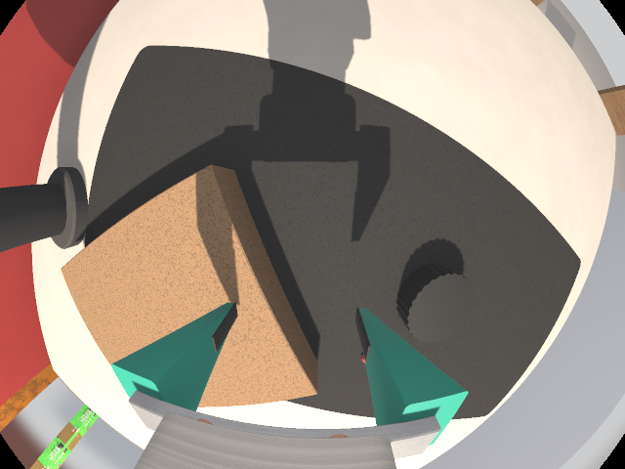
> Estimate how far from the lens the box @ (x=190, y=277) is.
12.3 cm.
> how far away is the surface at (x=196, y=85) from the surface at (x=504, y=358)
42.5 cm.
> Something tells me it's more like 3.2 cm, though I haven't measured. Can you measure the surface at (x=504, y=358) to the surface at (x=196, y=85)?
42.5 cm.
